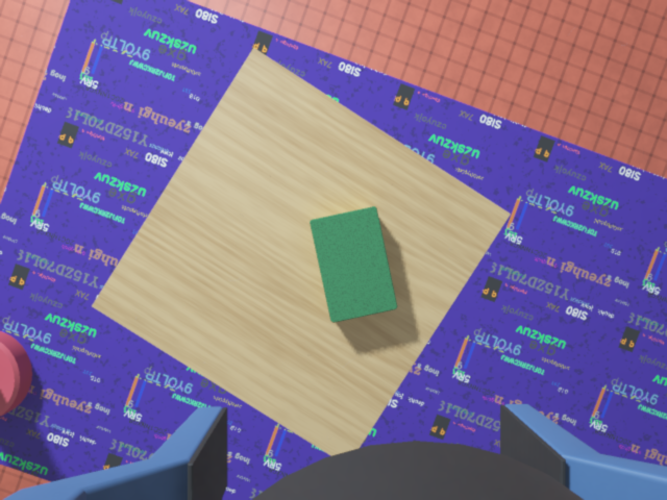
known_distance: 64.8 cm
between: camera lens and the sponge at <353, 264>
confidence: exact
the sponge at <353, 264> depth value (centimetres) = 64.8
